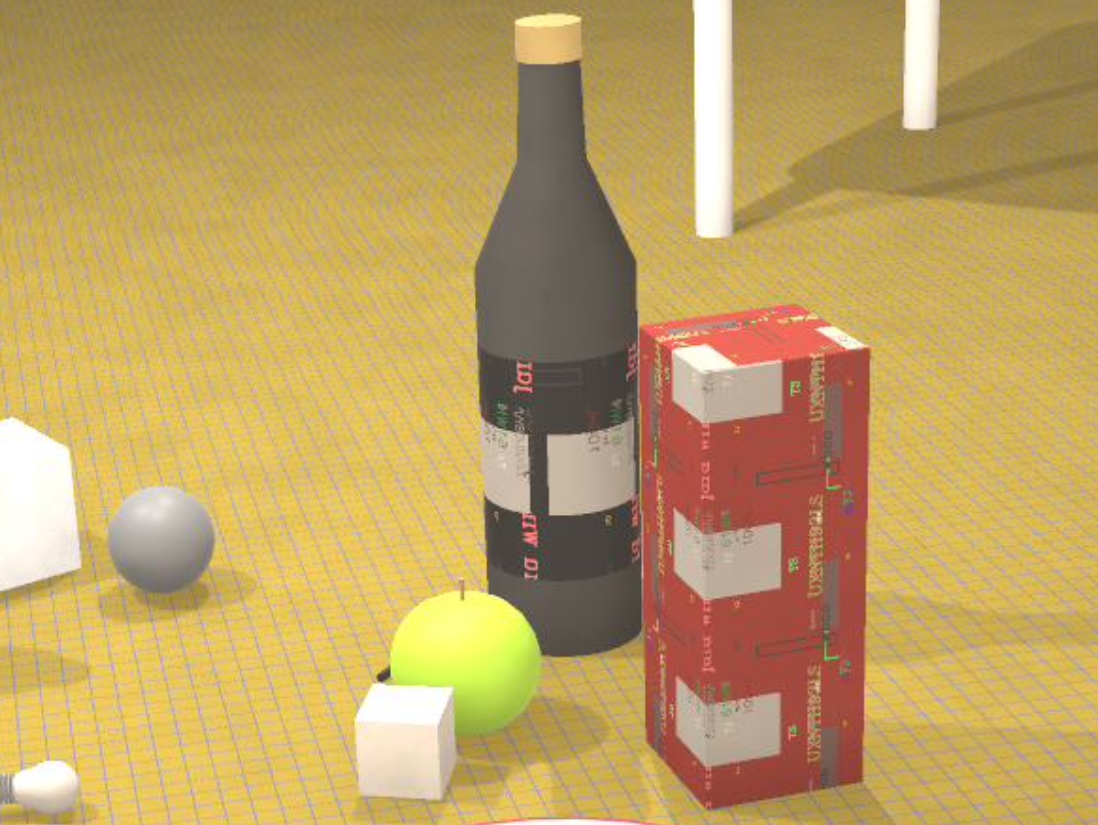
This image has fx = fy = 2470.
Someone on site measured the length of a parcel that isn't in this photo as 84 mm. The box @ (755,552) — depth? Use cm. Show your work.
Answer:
Physical span ≈ 20.7 cm
Opposite edges: (754, 310), (754, 801)
Apparent span = 801 - 310 = 491 px
Distance from the camera = focal length * physical span / apparent span = 2470 * 20.7 / 491 = 104.1 cm
